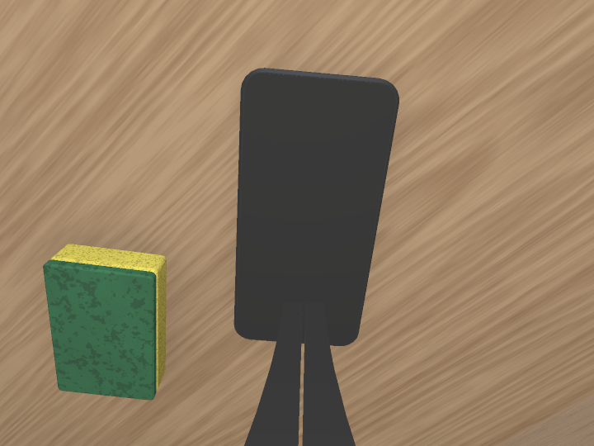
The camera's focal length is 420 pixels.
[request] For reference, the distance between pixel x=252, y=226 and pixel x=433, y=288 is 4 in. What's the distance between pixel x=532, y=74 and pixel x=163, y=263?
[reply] 7.5 in
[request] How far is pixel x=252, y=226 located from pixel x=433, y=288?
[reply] 4 in
